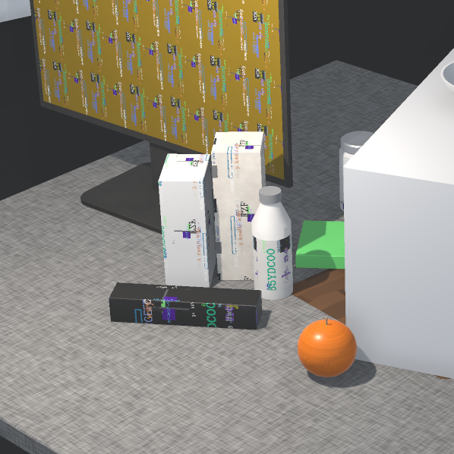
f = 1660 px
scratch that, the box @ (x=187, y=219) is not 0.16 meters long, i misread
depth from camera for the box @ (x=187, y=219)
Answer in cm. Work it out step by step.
Actual size ~ 18.2 cm
Endpoints: (183, 154), (191, 285)
Size in pixels = sqrt((191 - 183)**2 + (285 - 154)**2) = 131 px
Depth = focal length * actual size / size in pixels = 1660 * 18.2 / 131 = 230.6 cm
